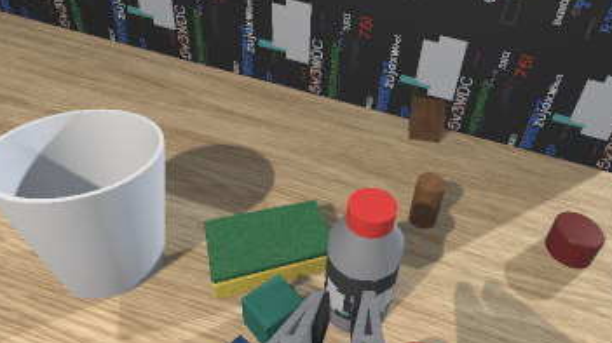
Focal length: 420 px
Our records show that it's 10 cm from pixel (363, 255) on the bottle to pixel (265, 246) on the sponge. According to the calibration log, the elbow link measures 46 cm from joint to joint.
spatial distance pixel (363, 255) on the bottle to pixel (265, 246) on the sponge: 10 cm.
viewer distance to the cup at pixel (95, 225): 28 cm.
